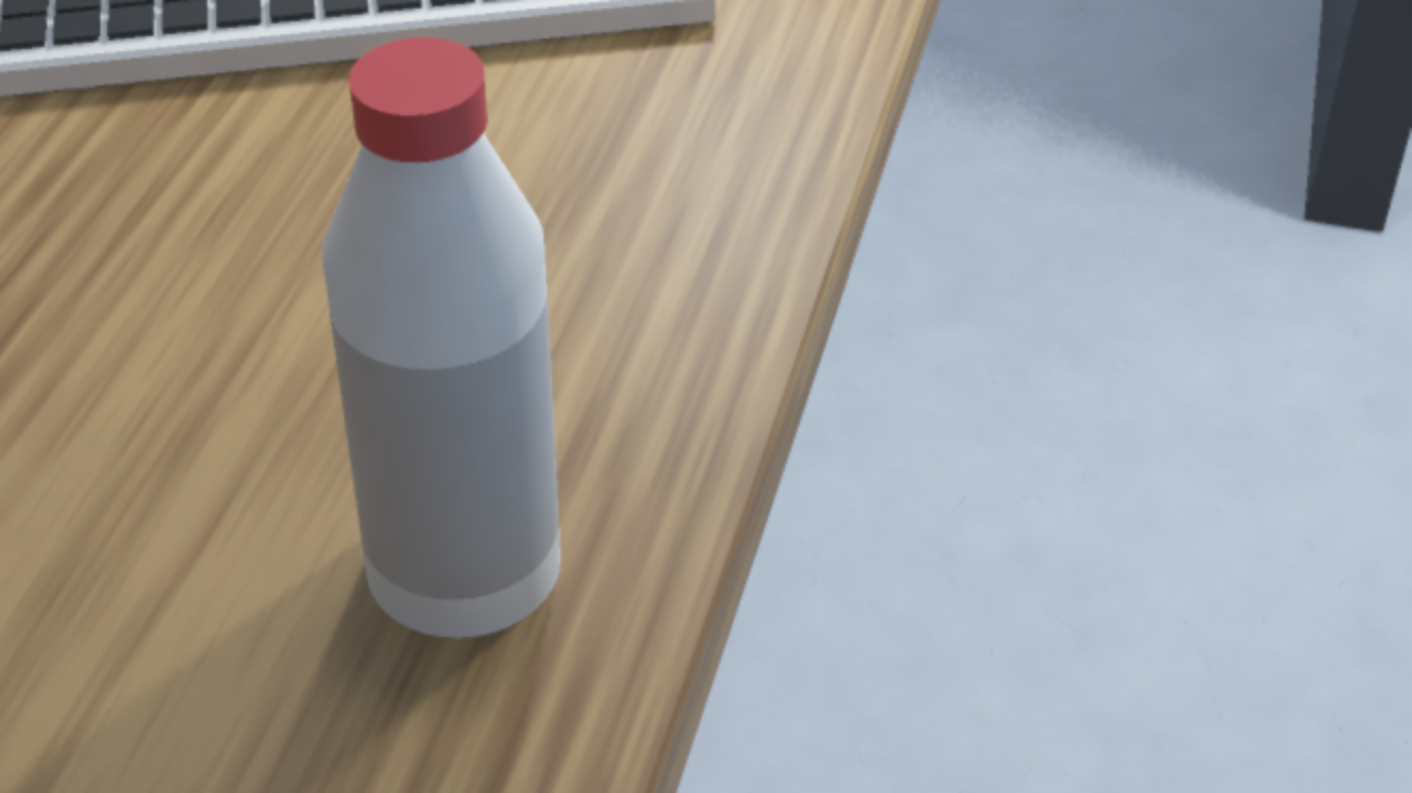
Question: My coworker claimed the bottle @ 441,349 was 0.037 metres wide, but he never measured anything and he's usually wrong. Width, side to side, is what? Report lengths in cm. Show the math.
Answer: Depth: about 50.1 cm
Endpoints: (334, 343), (548, 330)
Span in the image = sqrt((548 - 334)^2 + (343 - 330)^2) = 214 px
Focal length: about 2120 px
Real span = depth * span in the image / focal length = 50.1 * 214 / 2120 = 5.1 cm
